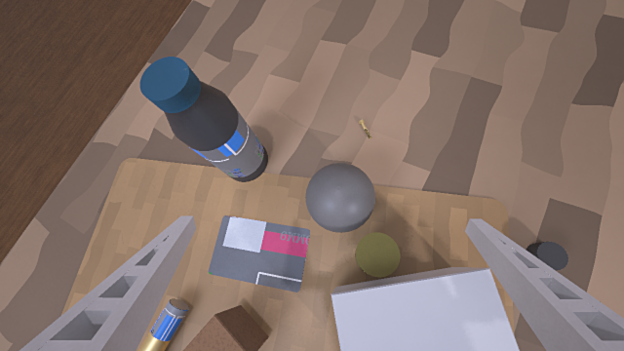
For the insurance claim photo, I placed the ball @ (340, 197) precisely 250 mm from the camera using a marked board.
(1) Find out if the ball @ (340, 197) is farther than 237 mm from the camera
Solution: yep
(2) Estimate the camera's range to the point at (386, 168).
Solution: 329 mm
